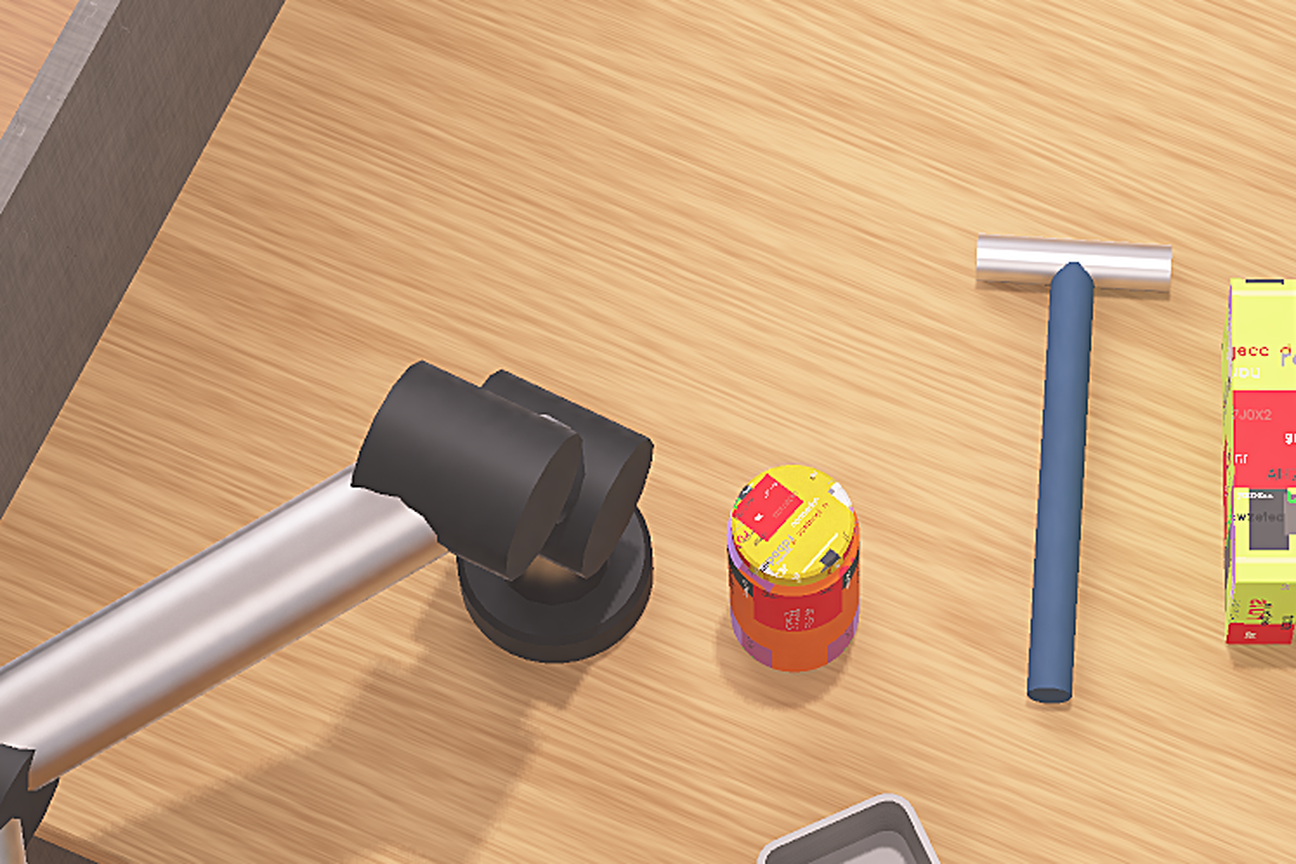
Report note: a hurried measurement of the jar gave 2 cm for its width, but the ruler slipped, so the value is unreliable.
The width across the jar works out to 7 cm.
